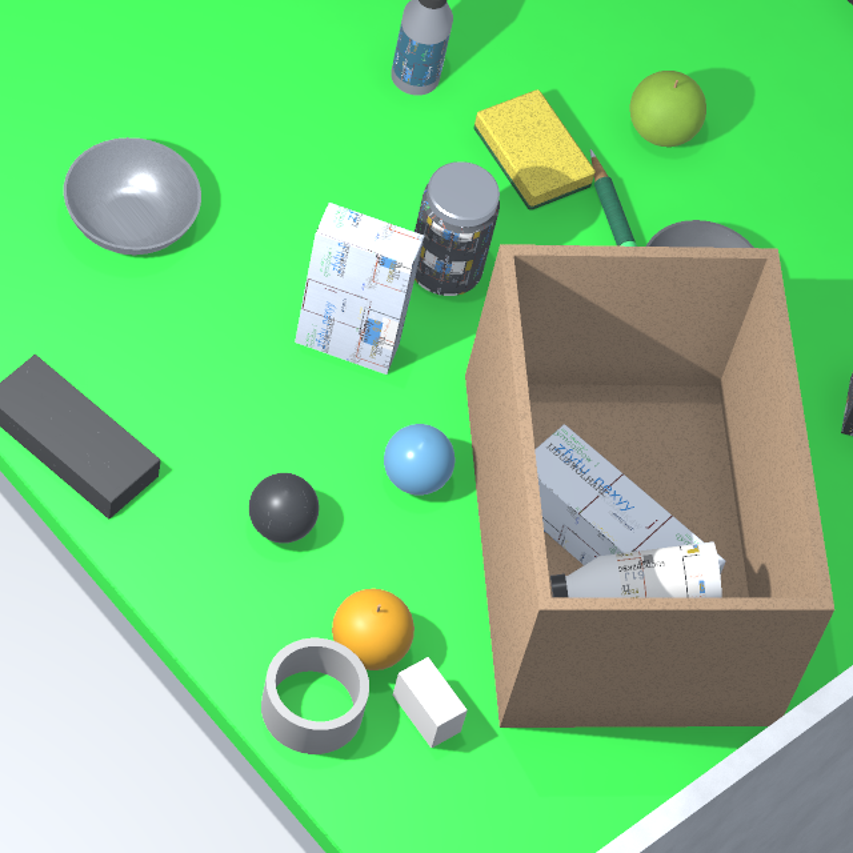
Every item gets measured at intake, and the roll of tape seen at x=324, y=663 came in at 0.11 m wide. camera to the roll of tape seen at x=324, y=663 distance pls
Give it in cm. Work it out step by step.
Actual span = 11.0 cm (given)
Endpoints: (265, 683), (364, 708)
Span in pixels = √((364 - 265)² + (708 - 683)²) = 102 px
Focal length ≈ 3500 px
Depth = focal length · actual span / span in pixels = 3500 · 11.0 / 102 = 377.5 cm
